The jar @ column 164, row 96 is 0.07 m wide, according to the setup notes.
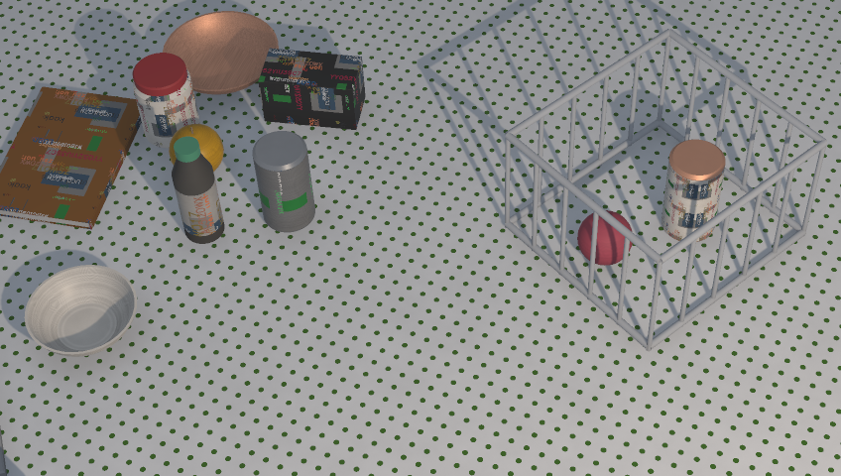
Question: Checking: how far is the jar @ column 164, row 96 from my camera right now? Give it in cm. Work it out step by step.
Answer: Actual span ≈ 7.0 cm (from the question)
Endpoints: (138, 106), (193, 92)
Span in pixels = √((193 - 138)² + (106 - 92)²) = 57 px
Focal length ≈ 1560 px
Depth = focal length · actual span / span in pixels = 1560 · 7.0 / 57 = 191.6 cm
